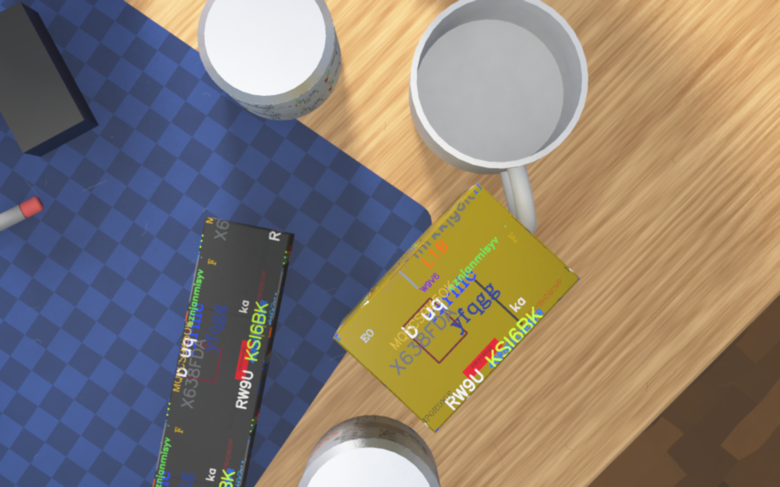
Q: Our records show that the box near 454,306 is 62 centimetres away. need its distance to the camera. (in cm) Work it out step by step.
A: Distance: about 62.0 cm (given)
Answer: 62.0 cm
